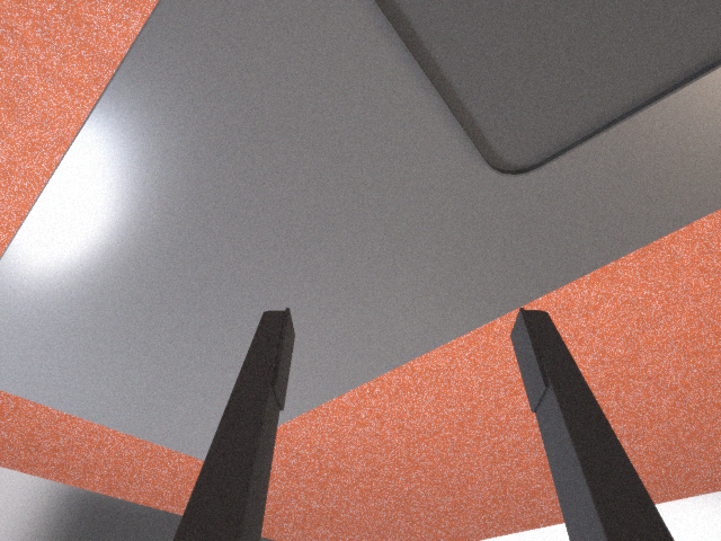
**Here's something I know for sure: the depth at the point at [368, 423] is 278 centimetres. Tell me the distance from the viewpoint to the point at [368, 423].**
278 centimetres.

